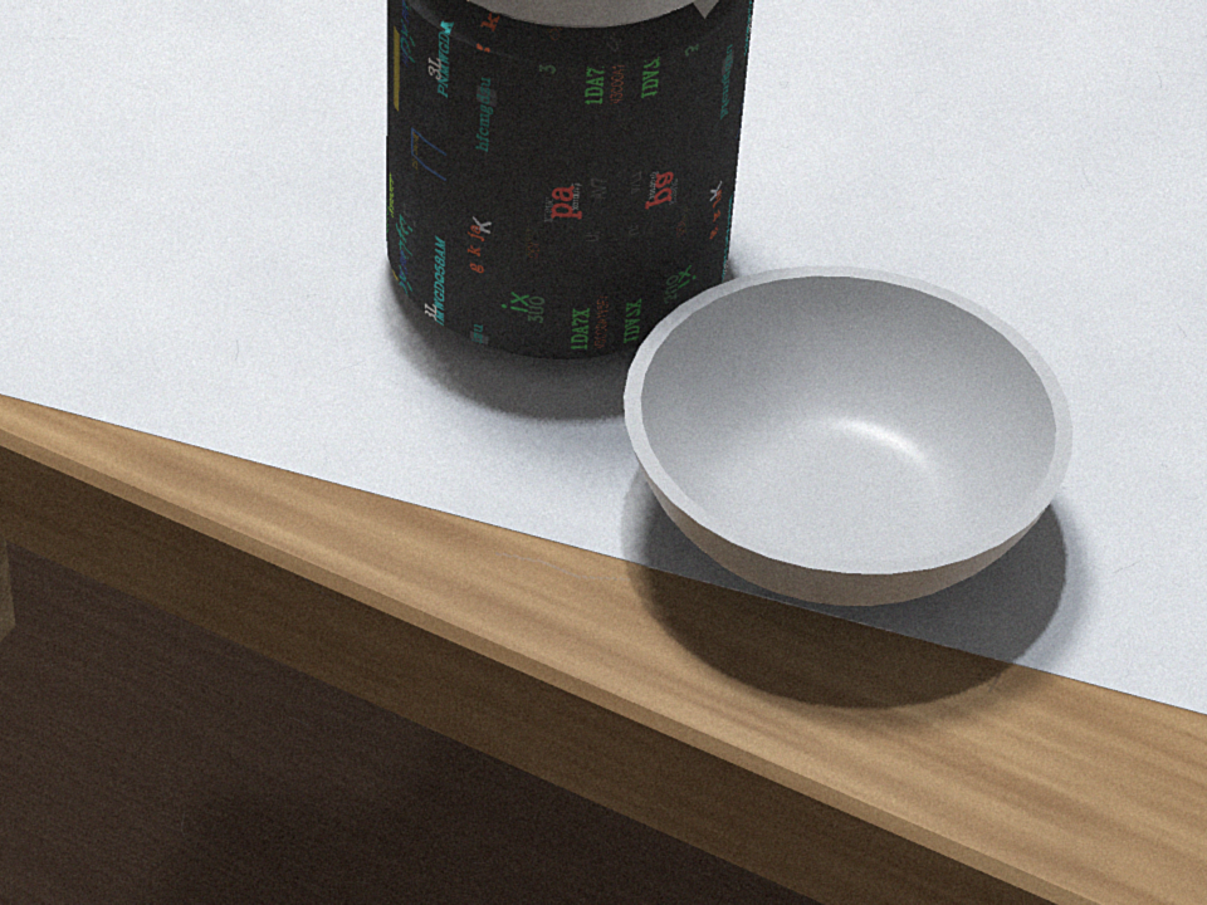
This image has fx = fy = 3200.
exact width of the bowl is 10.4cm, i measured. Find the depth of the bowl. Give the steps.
Physical size ≈ 10.4 cm (from the question)
Endpoints: (630, 435), (1071, 435)
Size in pixels = 1071 - 630 = 441 px
Depth = focal length * physical size / size in pixels = 3200 * 10.4 / 441 = 75.5 cm
